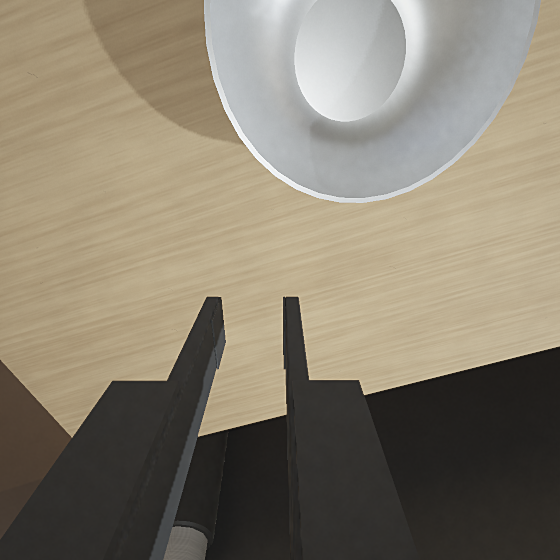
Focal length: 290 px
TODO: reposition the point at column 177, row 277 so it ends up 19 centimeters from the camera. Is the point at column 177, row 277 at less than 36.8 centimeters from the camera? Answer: Yep.
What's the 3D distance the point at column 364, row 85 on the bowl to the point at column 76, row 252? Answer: Approximately 25.8 centimeters.
